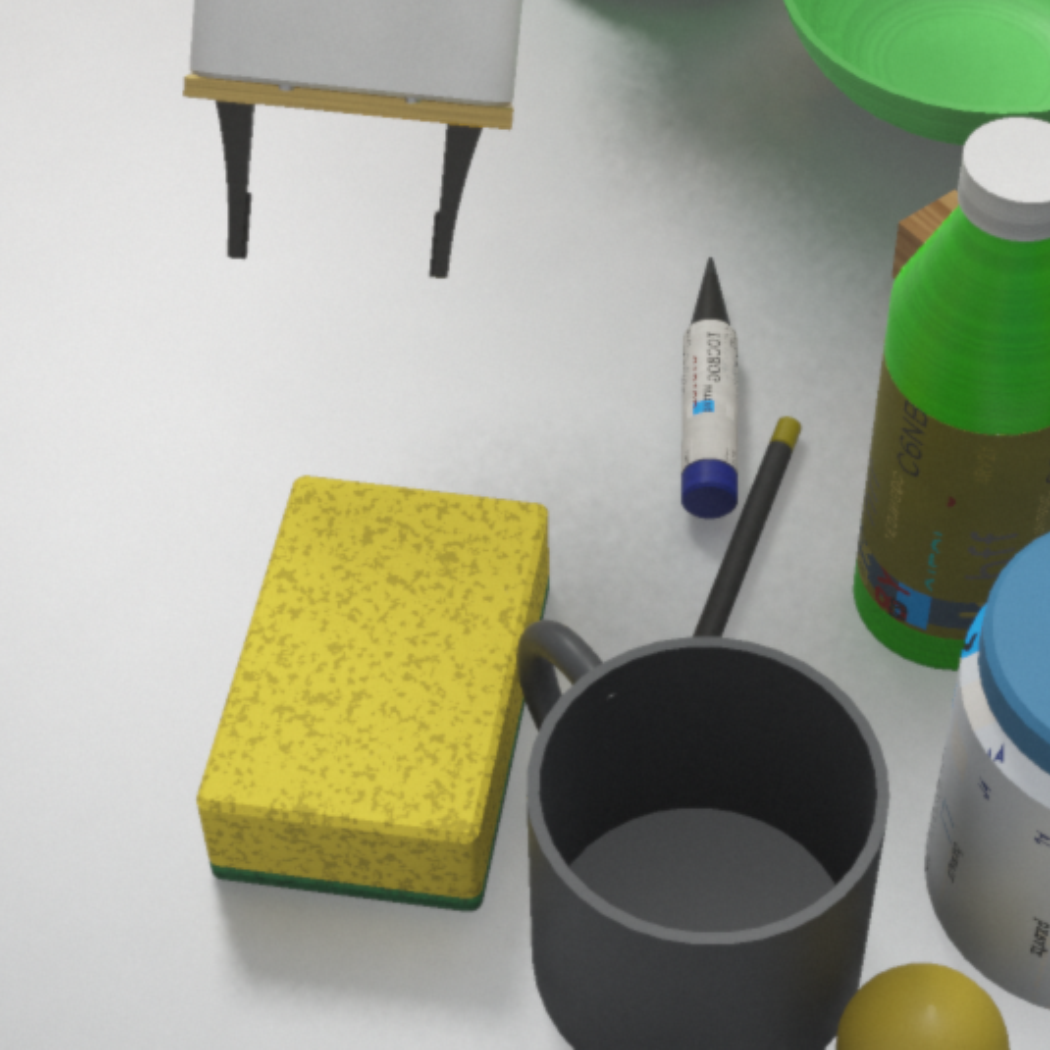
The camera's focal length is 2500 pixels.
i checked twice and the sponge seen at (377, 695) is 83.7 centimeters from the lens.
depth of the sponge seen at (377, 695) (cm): 83.7
